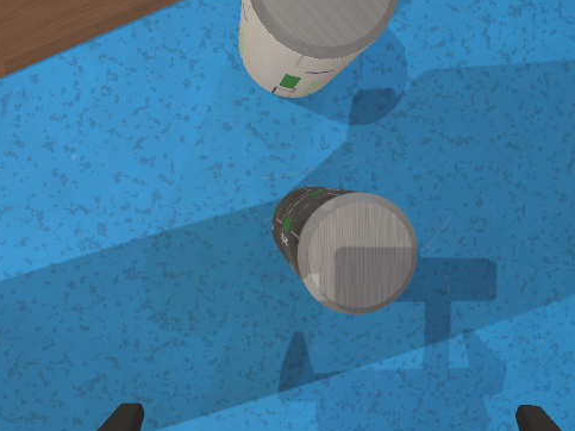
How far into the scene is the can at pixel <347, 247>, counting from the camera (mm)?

214

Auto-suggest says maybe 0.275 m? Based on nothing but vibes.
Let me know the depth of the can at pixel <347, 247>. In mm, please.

214

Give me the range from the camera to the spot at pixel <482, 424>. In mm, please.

375

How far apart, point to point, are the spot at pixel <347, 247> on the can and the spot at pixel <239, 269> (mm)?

144

